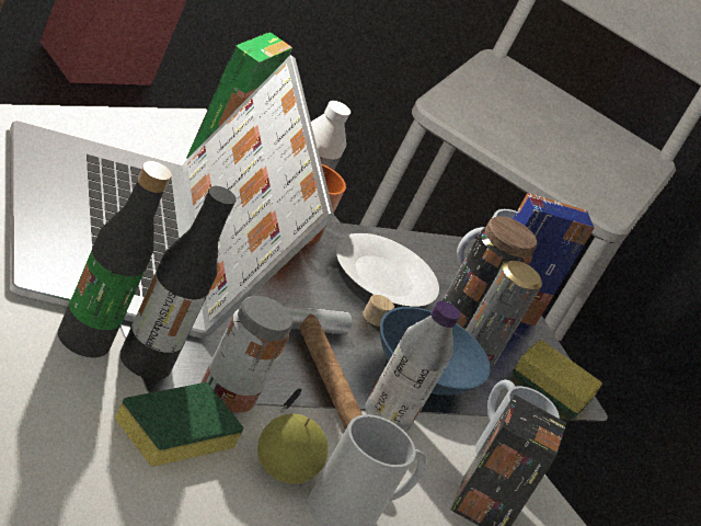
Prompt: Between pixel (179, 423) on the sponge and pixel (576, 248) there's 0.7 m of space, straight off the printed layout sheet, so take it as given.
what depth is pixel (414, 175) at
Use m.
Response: 4.1 m

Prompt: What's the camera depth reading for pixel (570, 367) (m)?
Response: 2.3 m

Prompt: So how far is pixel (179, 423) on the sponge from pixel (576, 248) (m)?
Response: 0.7 m

